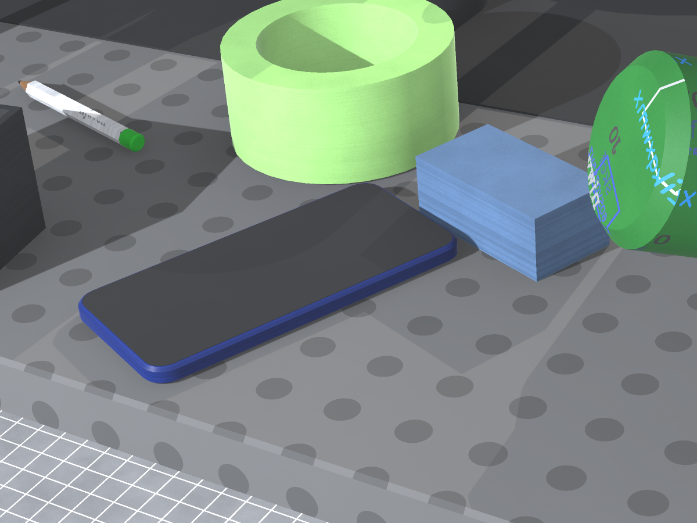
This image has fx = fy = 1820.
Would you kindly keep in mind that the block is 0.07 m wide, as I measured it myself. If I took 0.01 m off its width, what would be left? 0.06 m
